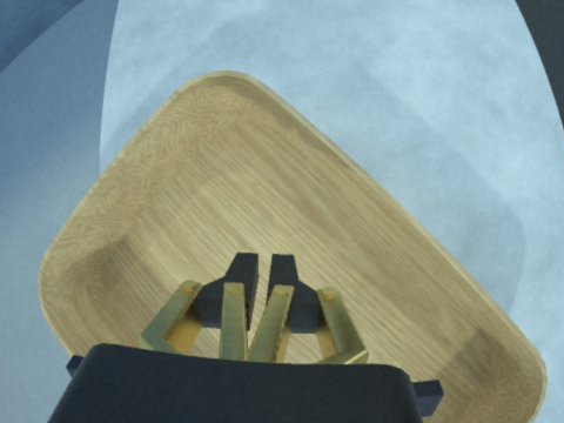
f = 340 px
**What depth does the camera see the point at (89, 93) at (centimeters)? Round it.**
28 centimeters.

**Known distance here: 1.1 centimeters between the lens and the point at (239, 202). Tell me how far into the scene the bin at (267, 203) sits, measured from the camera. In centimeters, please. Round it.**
24 centimeters.

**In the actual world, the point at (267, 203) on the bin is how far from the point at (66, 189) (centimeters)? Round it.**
19 centimeters.

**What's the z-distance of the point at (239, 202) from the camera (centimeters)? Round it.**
About 24 centimeters, going by the photo. Is 1.1 centimeters a typo?

